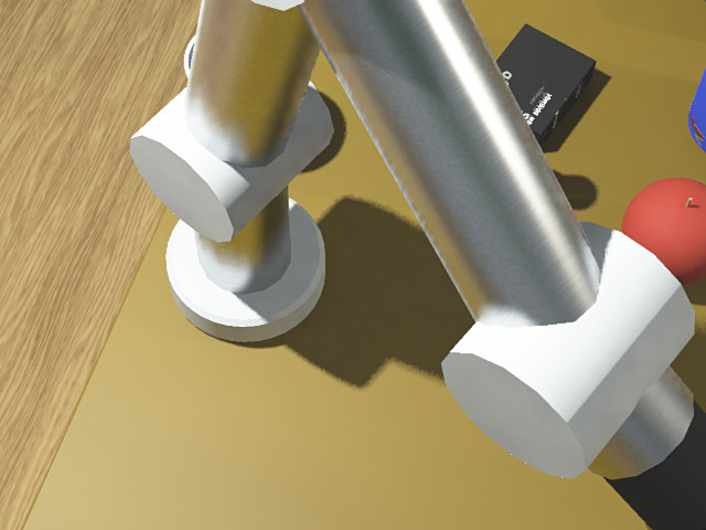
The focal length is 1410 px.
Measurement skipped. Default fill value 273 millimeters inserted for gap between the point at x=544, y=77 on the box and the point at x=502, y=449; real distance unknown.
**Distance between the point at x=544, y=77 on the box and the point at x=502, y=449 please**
324 millimeters

